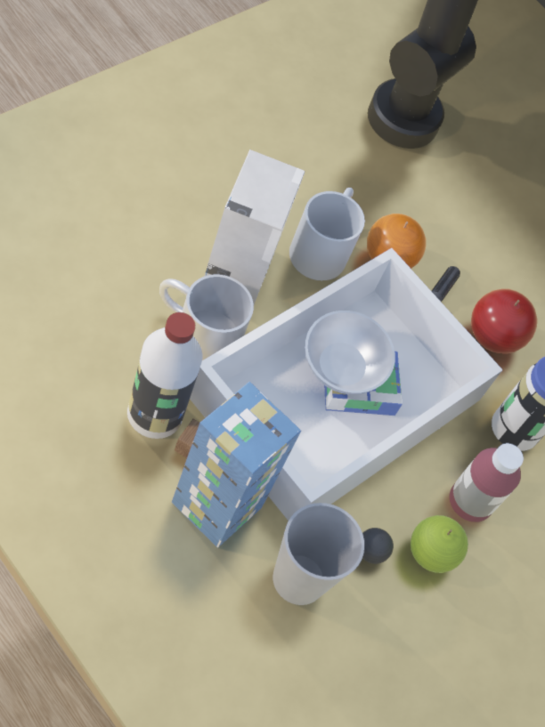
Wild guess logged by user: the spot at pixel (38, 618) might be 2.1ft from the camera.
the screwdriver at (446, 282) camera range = 5.3ft.
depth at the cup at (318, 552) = 4.5ft.
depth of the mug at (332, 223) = 5.2ft.
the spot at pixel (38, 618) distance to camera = 7.1ft.
